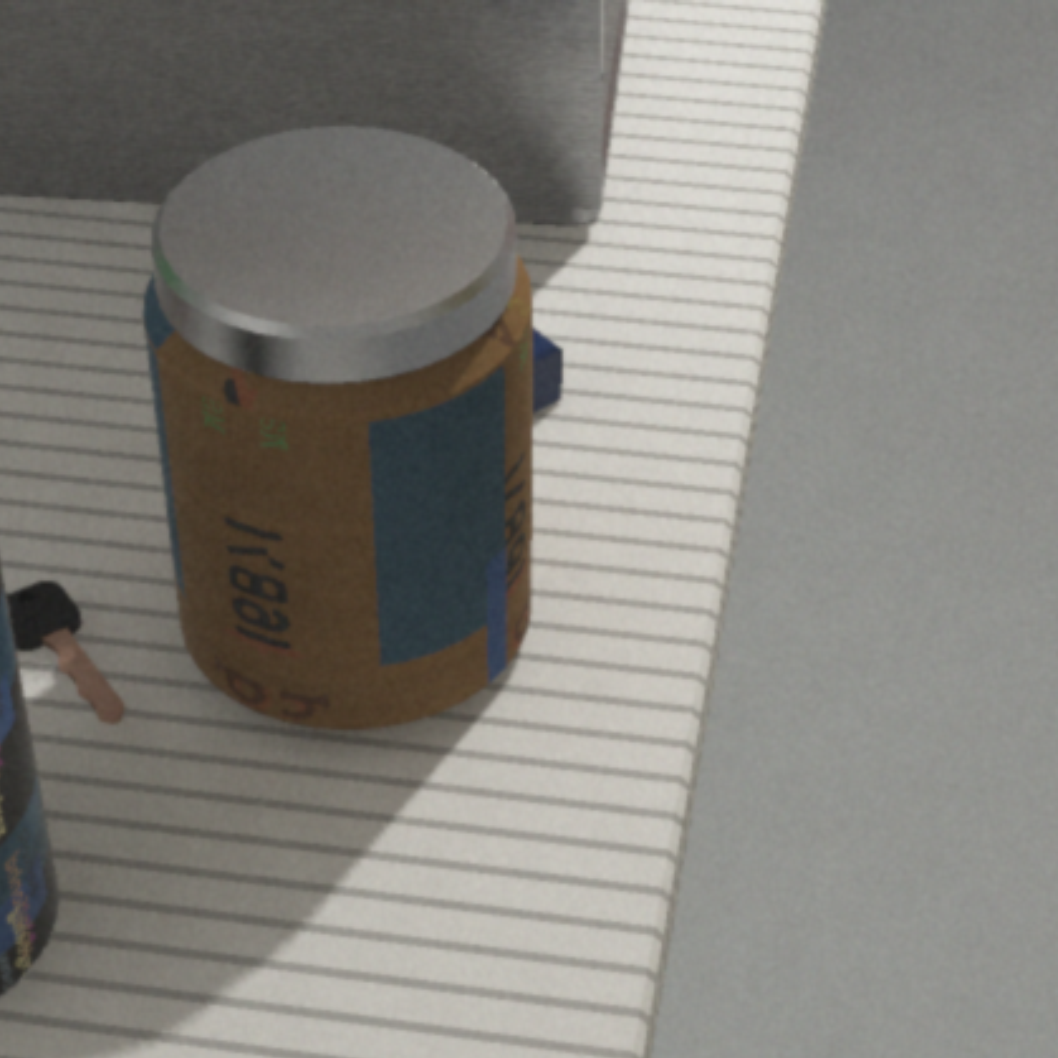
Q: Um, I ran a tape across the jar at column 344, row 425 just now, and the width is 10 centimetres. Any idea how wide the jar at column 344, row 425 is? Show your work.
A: Real size = 10.0 cm (your figure)
There's nothing to calculate: the width is 10.0 cm.
